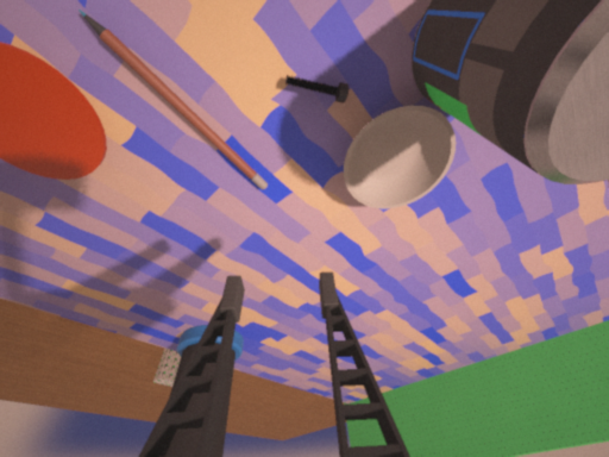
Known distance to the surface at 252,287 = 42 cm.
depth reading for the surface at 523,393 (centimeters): 61
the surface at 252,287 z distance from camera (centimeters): 42
